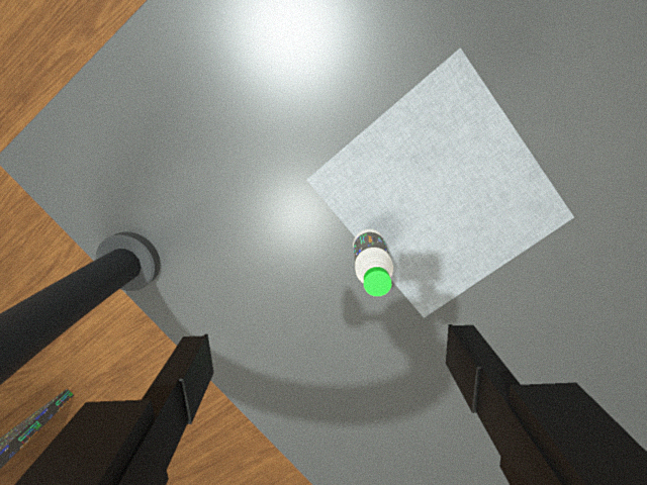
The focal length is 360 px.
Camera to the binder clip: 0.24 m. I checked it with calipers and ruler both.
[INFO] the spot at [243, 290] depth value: 0.56 m
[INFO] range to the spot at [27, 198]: 1.41 m
